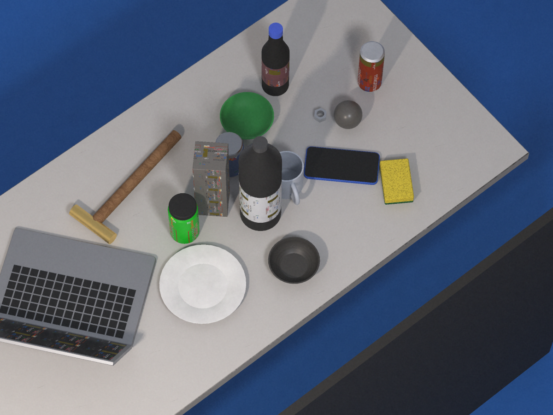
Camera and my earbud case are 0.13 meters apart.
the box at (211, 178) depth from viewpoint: 3.94 meters
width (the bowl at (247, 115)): 0.11 meters
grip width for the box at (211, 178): 0.07 meters
